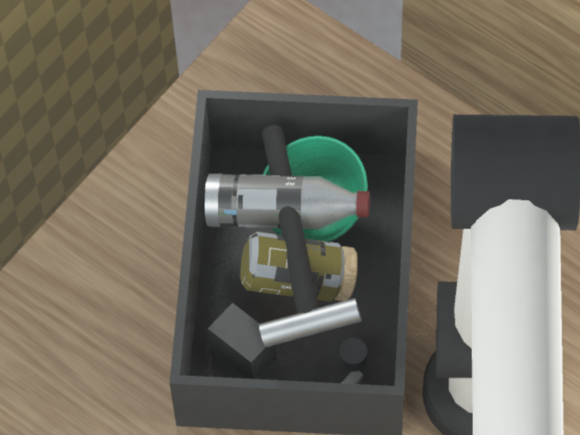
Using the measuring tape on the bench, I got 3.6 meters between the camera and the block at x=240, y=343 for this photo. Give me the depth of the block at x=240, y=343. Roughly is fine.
3.6 meters
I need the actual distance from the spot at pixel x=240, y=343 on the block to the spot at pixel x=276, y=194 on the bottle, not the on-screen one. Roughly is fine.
Around 0.2 meters
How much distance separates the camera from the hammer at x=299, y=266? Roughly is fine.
Around 3.5 meters
